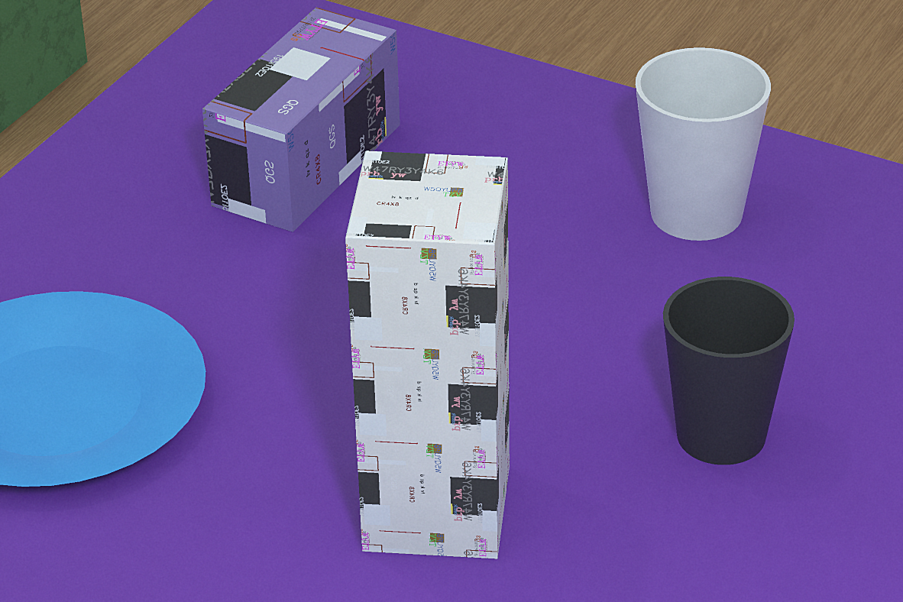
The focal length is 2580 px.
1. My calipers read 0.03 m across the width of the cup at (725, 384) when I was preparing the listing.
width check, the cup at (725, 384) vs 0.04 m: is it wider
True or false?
false
